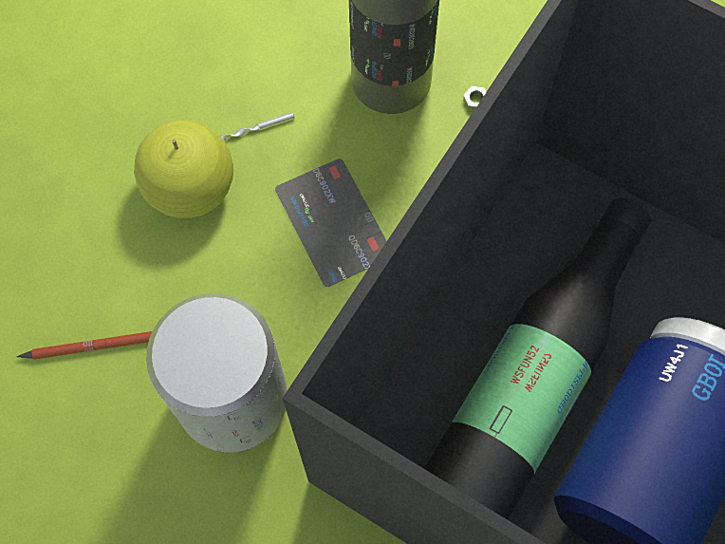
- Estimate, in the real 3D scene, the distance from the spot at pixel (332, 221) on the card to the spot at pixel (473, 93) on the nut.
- ~0.144m
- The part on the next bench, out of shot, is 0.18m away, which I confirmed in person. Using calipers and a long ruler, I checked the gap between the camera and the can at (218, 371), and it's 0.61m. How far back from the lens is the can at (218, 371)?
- 0.61m
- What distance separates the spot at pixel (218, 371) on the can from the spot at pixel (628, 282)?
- ~0.299m
